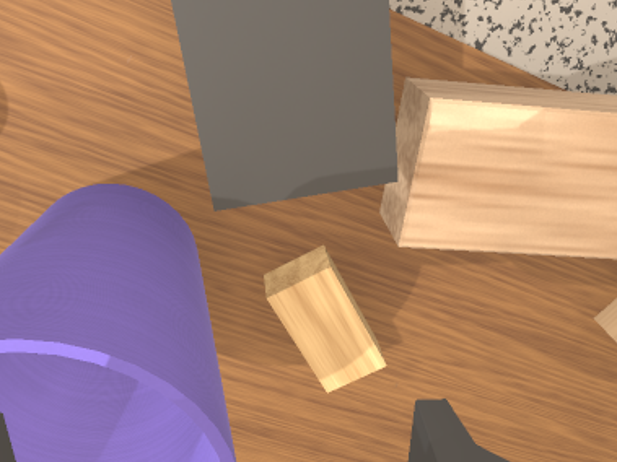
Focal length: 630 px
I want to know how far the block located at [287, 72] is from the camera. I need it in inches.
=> 6
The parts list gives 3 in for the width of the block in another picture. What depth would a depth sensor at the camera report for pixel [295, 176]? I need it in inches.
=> 7
